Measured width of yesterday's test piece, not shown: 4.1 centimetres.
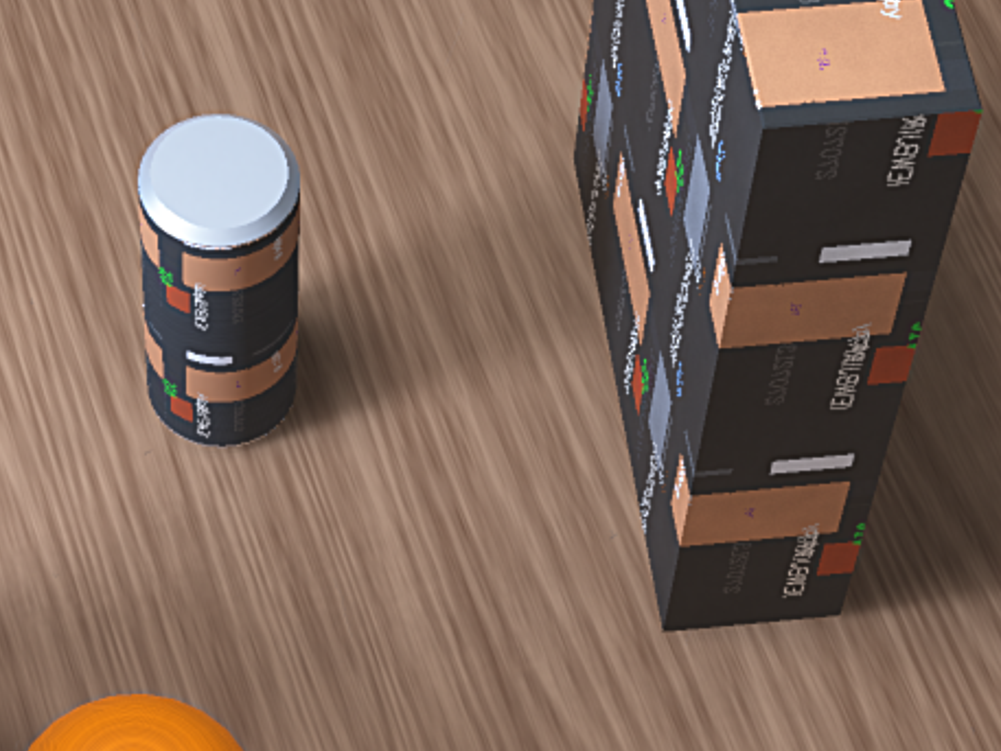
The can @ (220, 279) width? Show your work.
Distance: about 121.1 cm
Edge pixels: (143, 280), (296, 280)
Span in pixels = 296 - 143 = 153 px
Focal length: about 3650 px
Real span = distance * span in pixels / focal length = 121.1 * 153 / 3650 = 5.1 cm
